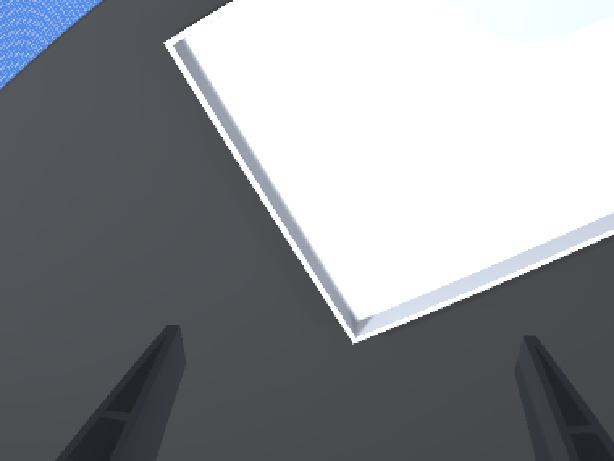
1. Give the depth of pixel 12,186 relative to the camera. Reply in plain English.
I'd say 40 cm.
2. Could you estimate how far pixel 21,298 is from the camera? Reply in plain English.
Depth: 44.5 cm.
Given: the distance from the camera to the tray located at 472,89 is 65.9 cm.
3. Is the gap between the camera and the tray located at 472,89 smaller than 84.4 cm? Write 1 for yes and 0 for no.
1
